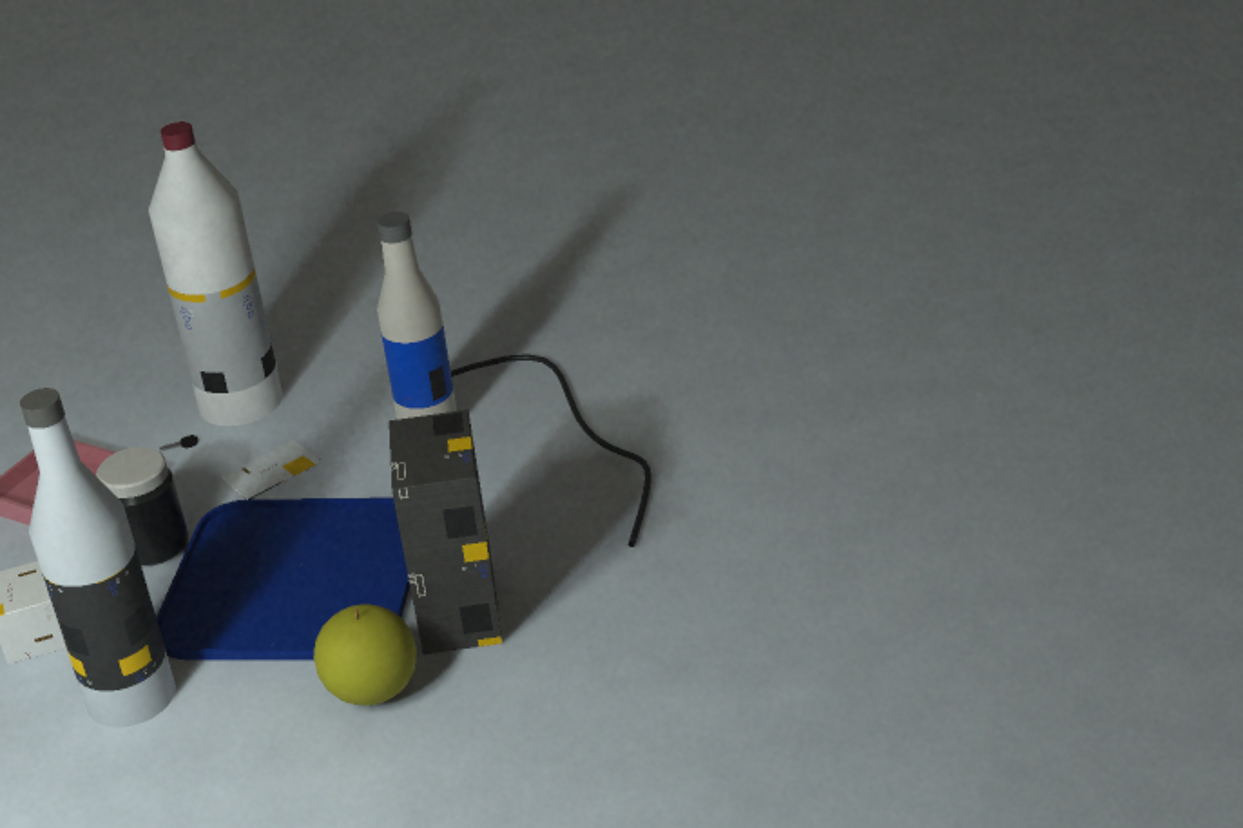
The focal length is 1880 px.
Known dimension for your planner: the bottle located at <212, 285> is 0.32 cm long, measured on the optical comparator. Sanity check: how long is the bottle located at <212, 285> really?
It looks closer to 0.32m, so I'd double-check that 0.32 cm.
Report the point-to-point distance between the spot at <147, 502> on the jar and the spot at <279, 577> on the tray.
0.14m.
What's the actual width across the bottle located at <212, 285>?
0.09m.
